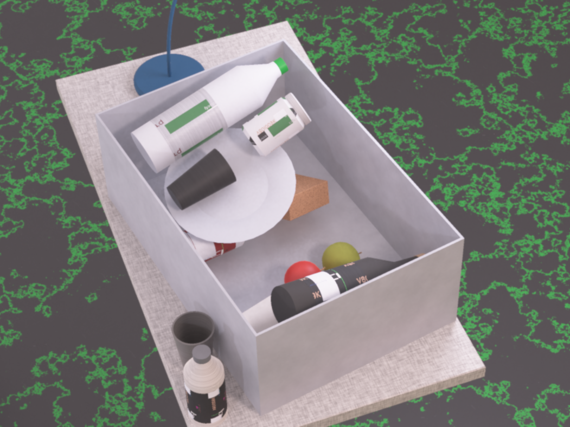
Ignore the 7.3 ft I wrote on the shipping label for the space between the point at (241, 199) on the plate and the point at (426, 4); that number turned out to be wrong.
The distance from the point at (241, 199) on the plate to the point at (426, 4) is 6.4 ft.
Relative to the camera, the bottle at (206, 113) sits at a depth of 8.8 ft.
